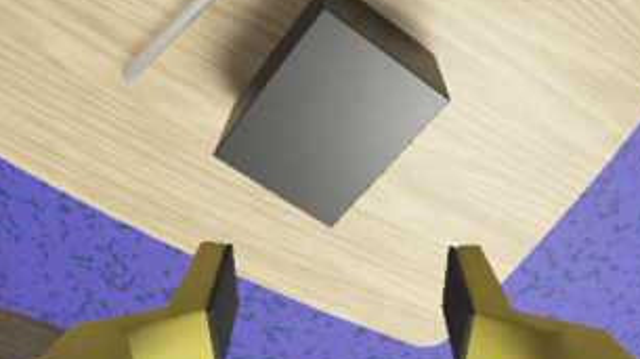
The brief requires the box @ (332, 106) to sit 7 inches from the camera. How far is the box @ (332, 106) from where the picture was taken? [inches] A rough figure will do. about 9 inches
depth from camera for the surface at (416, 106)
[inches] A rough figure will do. about 9 inches
